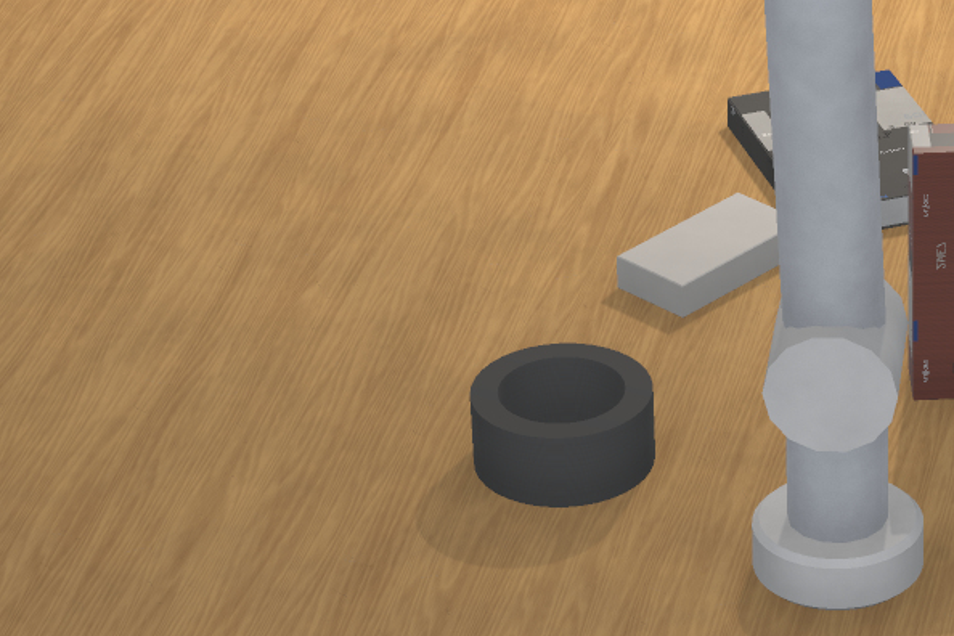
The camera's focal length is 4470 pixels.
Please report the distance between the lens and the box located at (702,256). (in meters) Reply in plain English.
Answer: The depth is 2.84m.
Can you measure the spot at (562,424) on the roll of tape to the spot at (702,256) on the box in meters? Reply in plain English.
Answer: About 0.25m.
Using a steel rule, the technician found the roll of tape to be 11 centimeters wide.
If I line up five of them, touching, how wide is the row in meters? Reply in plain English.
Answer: It works out to 0.55m.
